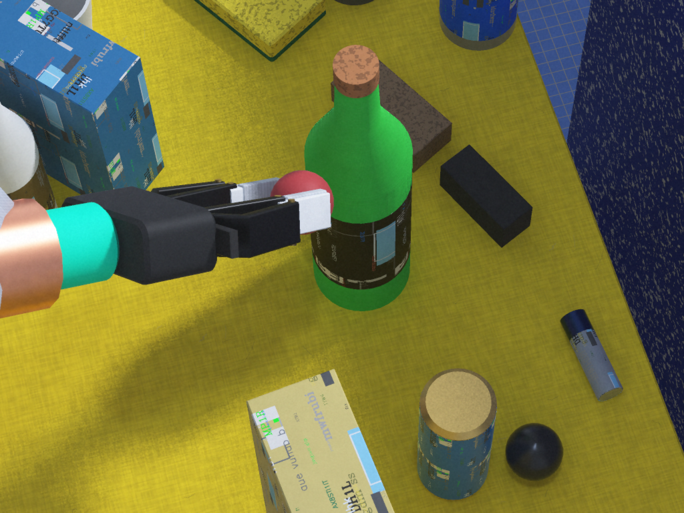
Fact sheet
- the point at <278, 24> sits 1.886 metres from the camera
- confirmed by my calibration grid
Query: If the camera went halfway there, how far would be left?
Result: 0.943 metres
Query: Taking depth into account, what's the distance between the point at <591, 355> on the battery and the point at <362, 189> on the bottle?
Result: About 0.302 metres
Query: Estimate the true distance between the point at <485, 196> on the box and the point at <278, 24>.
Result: About 0.282 metres
